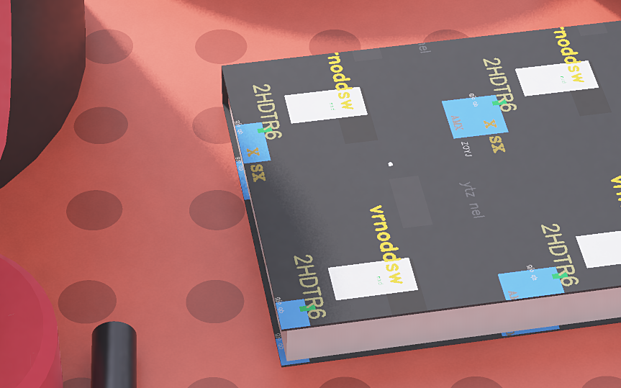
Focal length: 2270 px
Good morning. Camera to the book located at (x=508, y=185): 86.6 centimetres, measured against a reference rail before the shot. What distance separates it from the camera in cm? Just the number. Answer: 86.6
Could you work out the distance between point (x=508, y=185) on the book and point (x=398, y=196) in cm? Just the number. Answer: 4.3
